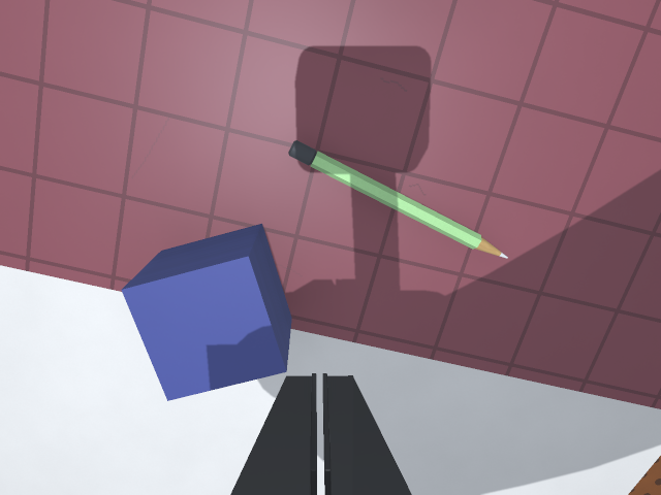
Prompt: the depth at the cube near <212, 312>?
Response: around 18.4 cm

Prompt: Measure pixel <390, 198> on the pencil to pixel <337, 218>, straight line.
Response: around 2.7 cm

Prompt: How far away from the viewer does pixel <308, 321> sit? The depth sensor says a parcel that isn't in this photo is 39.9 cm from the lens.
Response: around 24.2 cm

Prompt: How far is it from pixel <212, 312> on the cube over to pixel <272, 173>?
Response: around 7.1 cm

